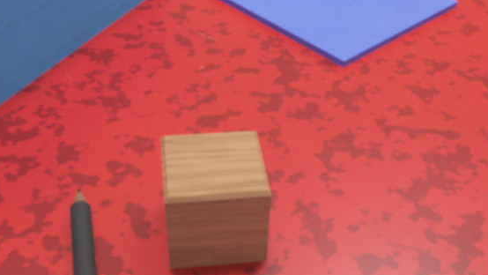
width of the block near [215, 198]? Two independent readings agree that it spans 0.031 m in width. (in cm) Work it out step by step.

Physical size ≈ 3.1 cm (as stated)
There's nothing to calculate: the width is 3.1 cm.
